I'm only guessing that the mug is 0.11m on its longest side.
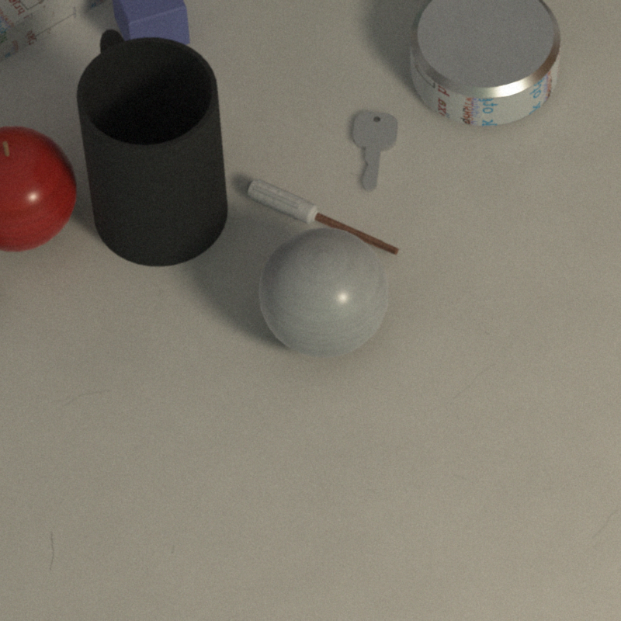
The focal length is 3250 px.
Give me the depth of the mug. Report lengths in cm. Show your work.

Actual size ≈ 13.0 cm
Endpoints: (142, 38), (162, 266)
Apparent size = √((162 − 142)² + (266 − 38)²) = 229 px
Depth = focal length × actual size / apparent size = 3250 × 13.0 / 229 = 184.5 cm
